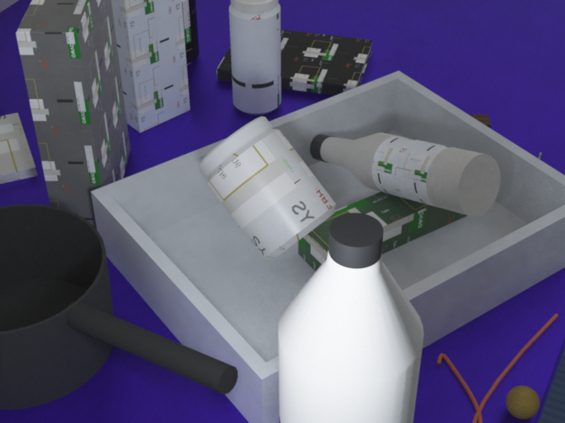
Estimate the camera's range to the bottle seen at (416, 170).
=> approximately 92.1 cm
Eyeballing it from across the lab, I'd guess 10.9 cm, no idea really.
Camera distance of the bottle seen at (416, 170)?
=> approximately 92.1 cm
